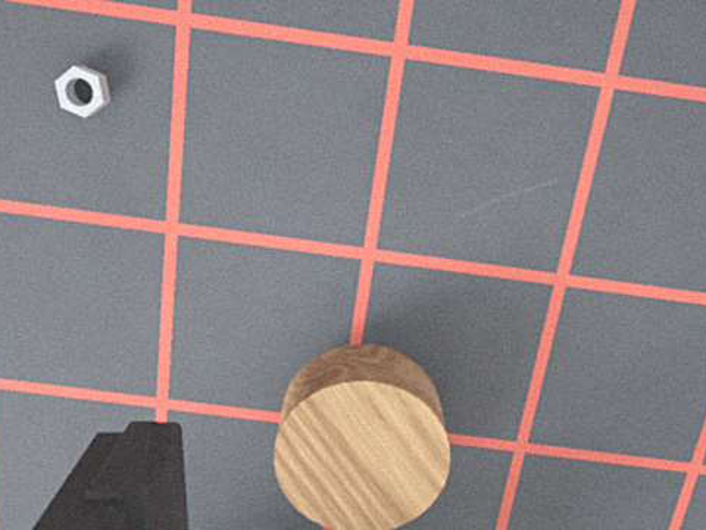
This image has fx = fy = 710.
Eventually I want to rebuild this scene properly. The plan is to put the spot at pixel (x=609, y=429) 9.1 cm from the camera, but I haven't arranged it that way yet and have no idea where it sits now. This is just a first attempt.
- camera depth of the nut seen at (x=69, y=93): 15.9 cm
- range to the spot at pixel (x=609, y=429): 18.8 cm
